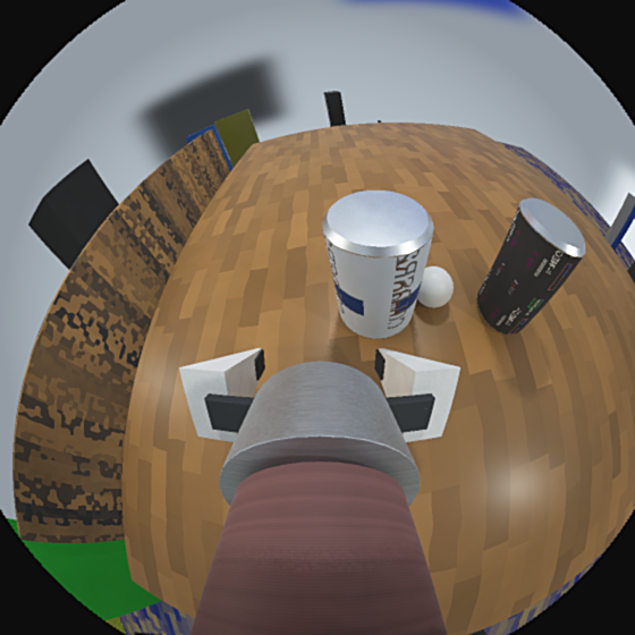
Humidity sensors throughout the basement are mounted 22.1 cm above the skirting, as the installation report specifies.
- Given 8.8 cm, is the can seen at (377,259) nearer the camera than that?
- no
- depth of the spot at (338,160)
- 44.4 cm
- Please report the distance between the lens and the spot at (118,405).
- 29.4 cm
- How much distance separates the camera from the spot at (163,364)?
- 23.9 cm
